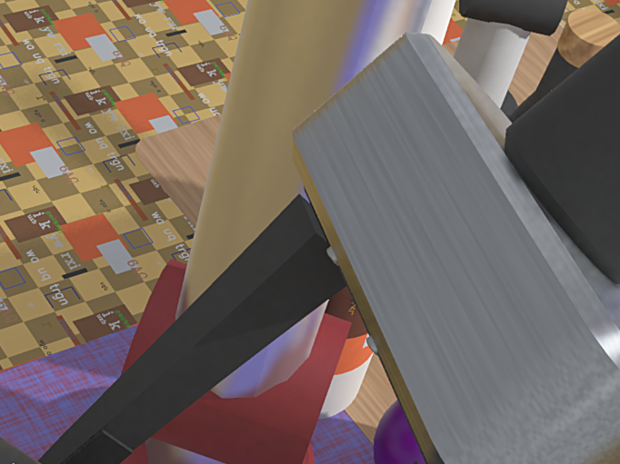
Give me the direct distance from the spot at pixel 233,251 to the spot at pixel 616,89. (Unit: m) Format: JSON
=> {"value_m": 0.374}
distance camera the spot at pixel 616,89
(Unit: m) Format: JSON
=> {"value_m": 0.341}
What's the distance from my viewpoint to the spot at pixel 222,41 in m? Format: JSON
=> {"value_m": 2.128}
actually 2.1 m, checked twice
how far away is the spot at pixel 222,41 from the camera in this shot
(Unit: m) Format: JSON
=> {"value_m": 2.1}
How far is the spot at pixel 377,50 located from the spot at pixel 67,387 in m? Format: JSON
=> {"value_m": 0.374}
